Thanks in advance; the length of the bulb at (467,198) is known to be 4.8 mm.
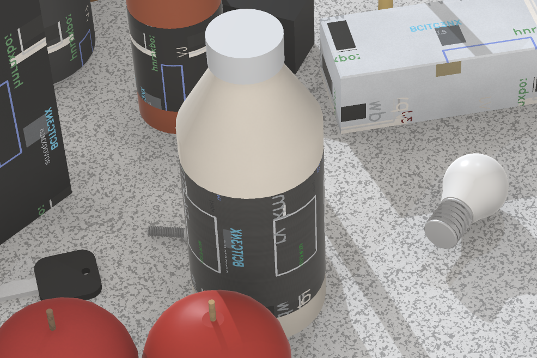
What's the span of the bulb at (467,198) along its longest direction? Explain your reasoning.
4.8 mm can't be right, so I'll go by the picture.
Depth ≈ 70.1 cm
Endpoints: (426, 235), (498, 163)
Span in pixels = √((498 - 426)² + (235 - 163)²) = 102 px
Focal length ≈ 1550 px
Physical span = depth × span in pixels / focal length = 70.1 × 102 / 1550 = 4.6 cm
